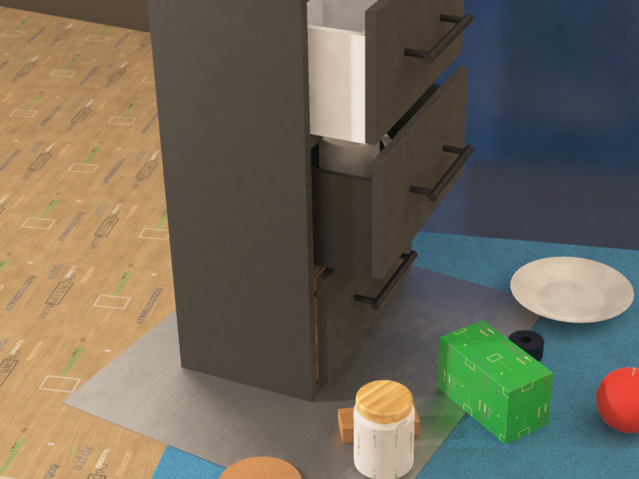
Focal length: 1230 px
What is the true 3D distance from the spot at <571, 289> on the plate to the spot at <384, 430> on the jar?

They're about 46 centimeters apart.

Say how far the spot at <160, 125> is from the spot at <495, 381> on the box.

They're about 47 centimeters apart.

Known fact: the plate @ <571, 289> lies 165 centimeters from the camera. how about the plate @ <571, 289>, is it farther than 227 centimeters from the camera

no

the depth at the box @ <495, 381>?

It's 137 centimeters away.

